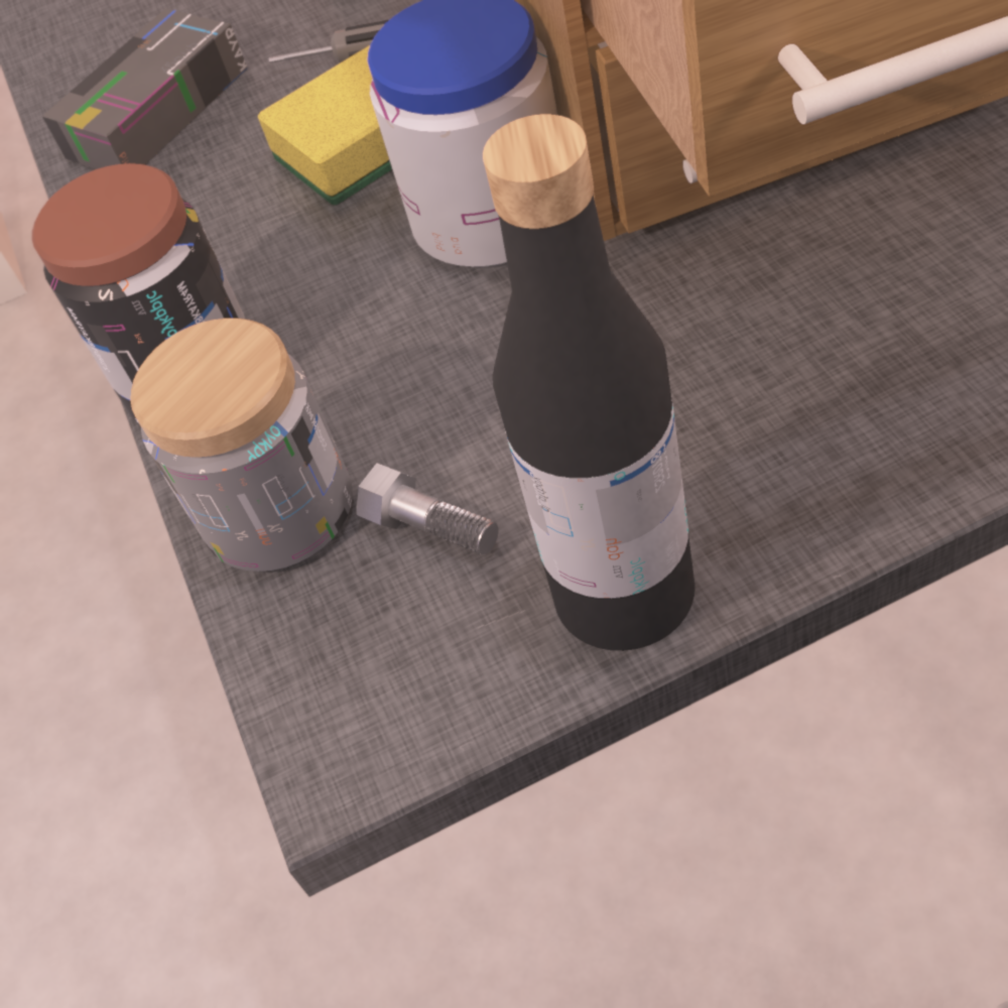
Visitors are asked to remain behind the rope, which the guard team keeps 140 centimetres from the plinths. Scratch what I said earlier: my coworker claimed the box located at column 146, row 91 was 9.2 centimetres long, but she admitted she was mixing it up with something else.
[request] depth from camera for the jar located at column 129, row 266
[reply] 57.9 centimetres
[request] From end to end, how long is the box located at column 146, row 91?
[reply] 12.9 centimetres
